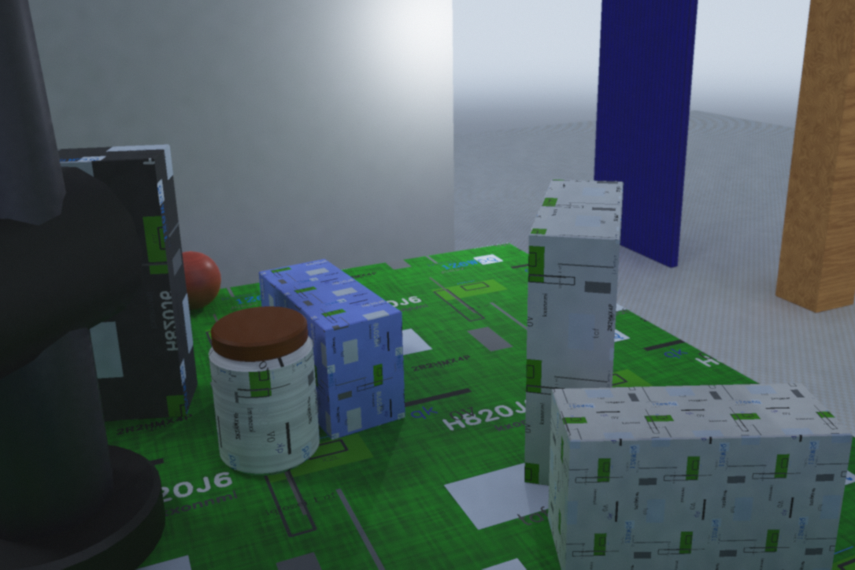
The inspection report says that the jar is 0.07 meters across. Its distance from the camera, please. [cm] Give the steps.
Actual size = 7.0 cm (as stated)
Endpoints: (213, 396), (315, 385)
Size in the image = √((315 - 213)² + (396 - 385)²) = 103 px
Focal length ≈ 790 px
Distance from the camera = focal length · actual size / size in the image = 790 · 7.0 / 103 = 53.7 cm
